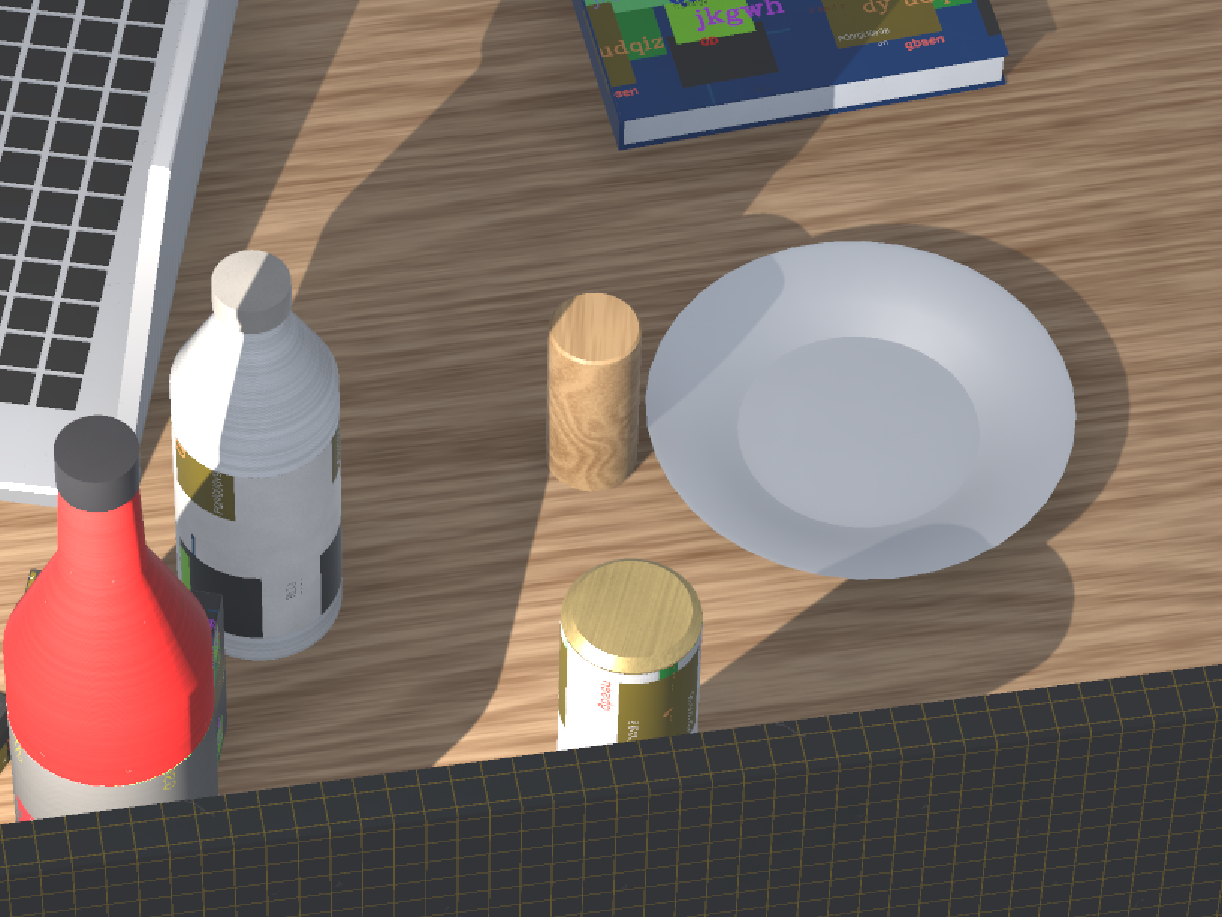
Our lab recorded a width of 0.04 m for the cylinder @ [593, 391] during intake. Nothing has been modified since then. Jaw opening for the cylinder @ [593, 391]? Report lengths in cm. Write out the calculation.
Actual size ≈ 4.0 cm (given)
So the width is 4.0 cm.
